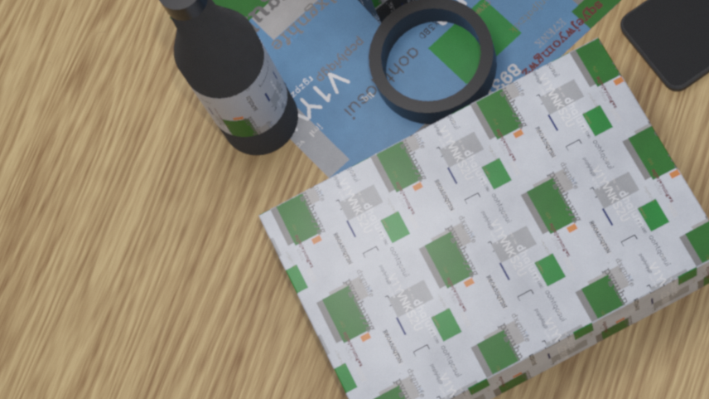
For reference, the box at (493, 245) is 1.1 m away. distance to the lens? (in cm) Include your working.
Distance ~ 110.0 cm (given)
No estimate is needed, so the answer is 110.0 cm.
